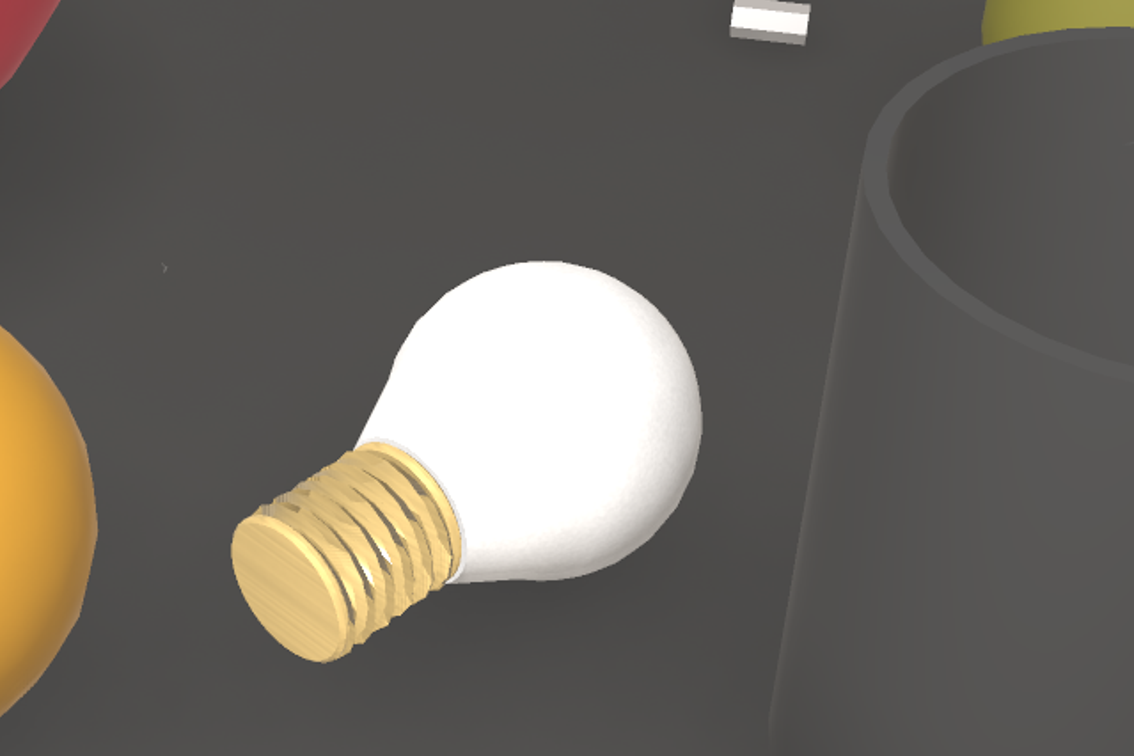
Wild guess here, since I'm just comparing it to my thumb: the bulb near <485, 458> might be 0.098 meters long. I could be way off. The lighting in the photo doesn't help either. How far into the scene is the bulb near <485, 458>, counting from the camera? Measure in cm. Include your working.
Actual span ≈ 7.6 cm
Endpoints: (329, 660), (647, 301)
Span in the image = √((647 - 329)² + (660 - 301)²) = 480 px
Focal length ≈ 2360 px
Depth = focal length · actual span / span in the image = 2360 · 7.6 / 480 = 37.4 cm
